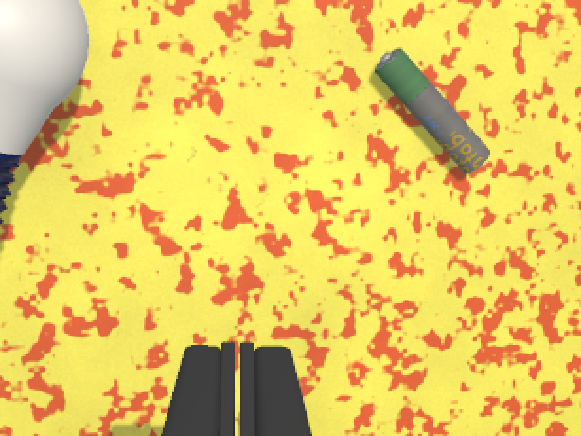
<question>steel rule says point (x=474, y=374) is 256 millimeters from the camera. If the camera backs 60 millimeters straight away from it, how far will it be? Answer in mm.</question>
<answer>316</answer>
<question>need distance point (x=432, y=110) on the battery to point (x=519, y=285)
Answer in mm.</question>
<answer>67</answer>
